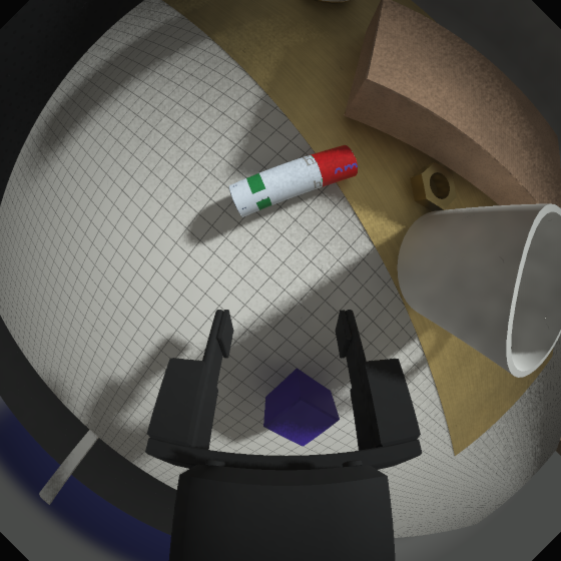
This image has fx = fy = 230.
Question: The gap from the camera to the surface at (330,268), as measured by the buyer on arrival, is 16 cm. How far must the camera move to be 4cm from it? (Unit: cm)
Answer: It works out to 12cm.

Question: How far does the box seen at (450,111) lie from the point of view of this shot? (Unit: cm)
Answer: 9cm.

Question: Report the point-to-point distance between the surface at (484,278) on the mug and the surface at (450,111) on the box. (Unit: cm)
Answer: 10.6cm

